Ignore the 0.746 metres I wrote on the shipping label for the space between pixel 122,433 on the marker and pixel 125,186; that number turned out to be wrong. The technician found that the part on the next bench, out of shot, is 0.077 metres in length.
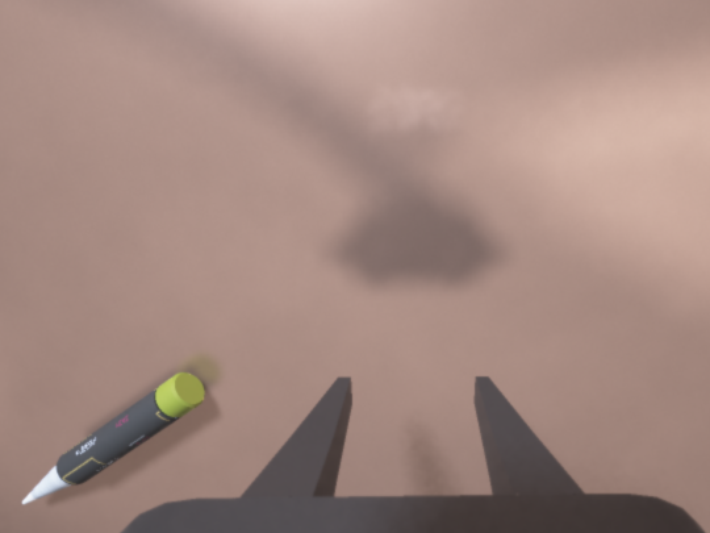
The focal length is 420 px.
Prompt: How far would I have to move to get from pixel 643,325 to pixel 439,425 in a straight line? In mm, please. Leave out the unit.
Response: 106

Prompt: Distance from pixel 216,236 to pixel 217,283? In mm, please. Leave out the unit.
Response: 21

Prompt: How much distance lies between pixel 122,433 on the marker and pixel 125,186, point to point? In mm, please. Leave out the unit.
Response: 108

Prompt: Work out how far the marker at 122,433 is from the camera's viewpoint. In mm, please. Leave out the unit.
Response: 204

